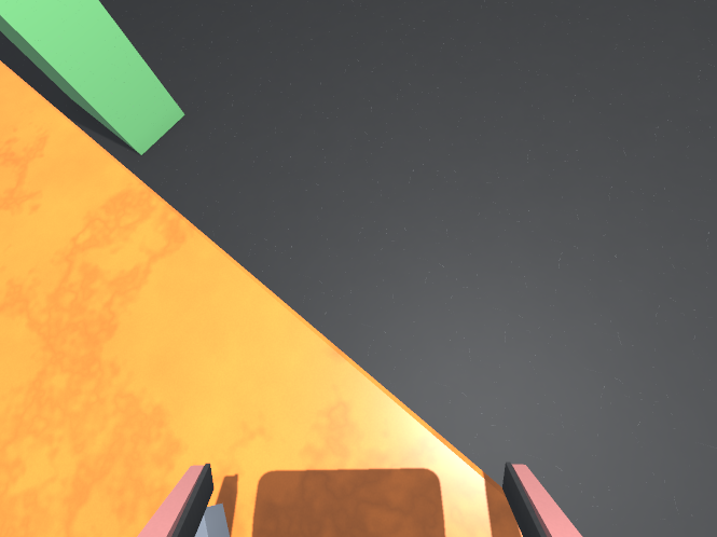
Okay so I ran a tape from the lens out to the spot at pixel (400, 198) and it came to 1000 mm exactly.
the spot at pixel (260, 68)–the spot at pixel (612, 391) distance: 1274 mm.
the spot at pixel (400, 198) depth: 1000 mm.
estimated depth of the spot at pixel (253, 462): 178 mm.
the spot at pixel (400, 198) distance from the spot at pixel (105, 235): 810 mm.
